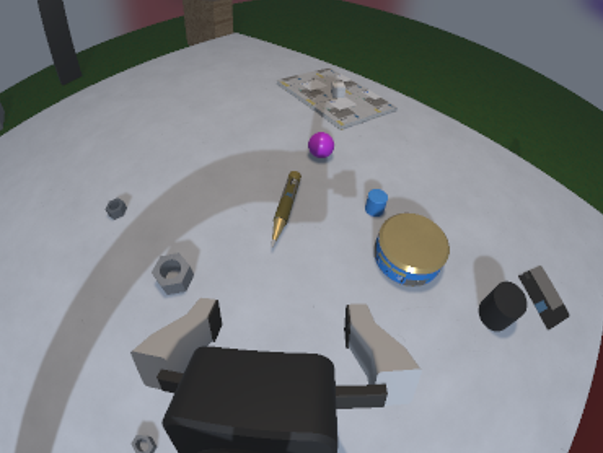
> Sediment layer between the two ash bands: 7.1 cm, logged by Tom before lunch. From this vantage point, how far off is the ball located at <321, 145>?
About 43.7 cm.
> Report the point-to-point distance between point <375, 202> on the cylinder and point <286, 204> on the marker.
Somewhere around 11 cm.
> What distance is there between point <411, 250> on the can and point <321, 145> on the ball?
Estimated: 20.3 cm.
